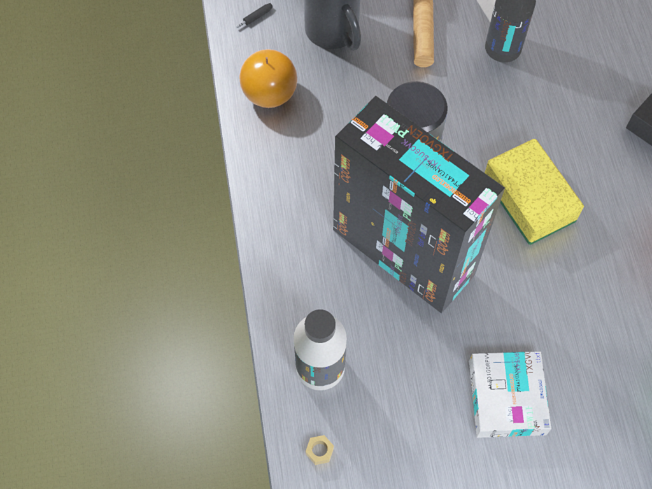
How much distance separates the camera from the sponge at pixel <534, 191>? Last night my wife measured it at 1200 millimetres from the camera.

1200 millimetres

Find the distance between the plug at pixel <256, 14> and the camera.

around 1348 millimetres

